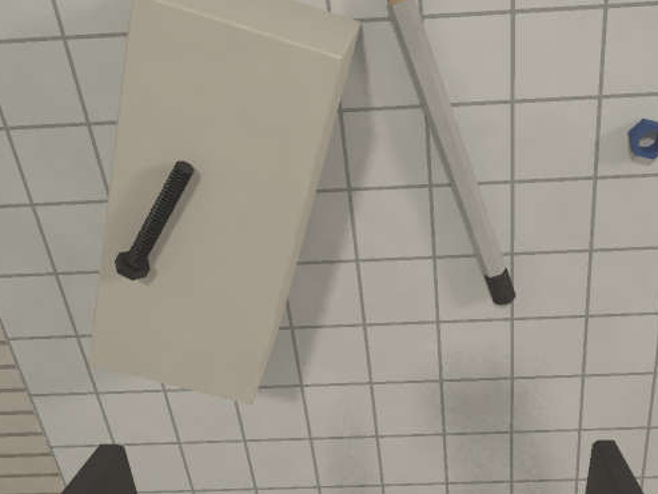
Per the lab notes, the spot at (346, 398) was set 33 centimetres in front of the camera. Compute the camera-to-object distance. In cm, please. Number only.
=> 33
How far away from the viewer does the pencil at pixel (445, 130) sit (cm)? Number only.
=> 25.2
